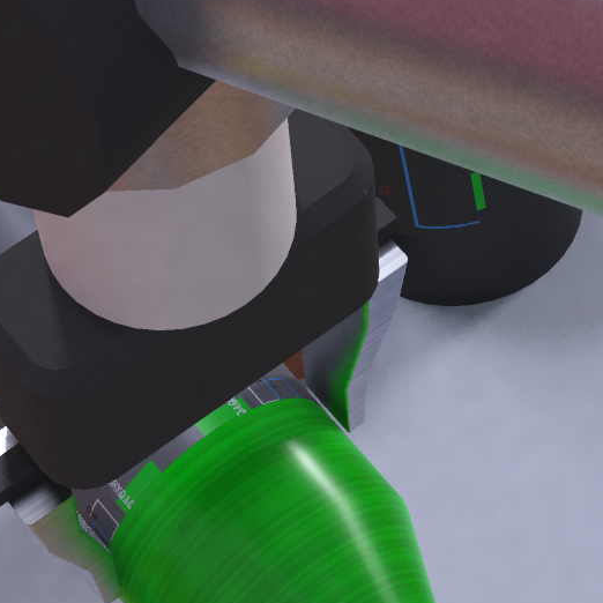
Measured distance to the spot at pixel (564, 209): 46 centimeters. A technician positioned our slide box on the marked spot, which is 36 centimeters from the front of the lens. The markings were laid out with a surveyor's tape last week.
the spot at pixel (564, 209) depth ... 46 centimeters.
